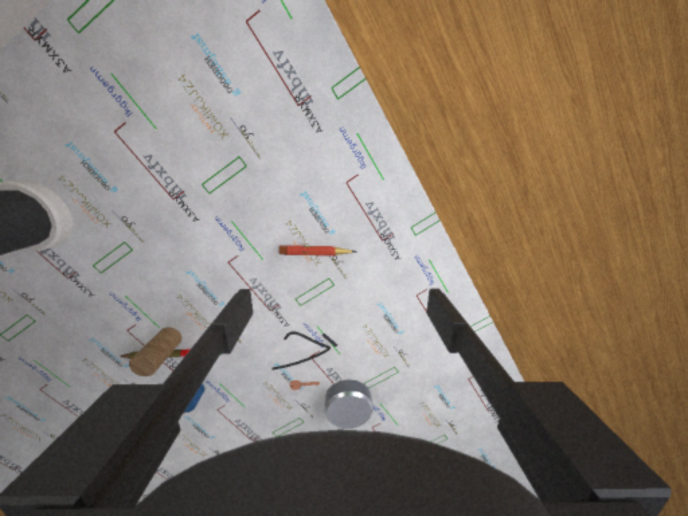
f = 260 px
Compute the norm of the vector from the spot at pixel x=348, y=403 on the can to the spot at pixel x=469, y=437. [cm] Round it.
Approximately 29 cm.
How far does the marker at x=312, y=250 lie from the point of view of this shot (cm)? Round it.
Close to 38 cm.
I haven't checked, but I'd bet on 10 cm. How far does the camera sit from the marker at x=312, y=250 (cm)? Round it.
That's 38 cm.
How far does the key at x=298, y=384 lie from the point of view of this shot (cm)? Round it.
It's 47 cm away.
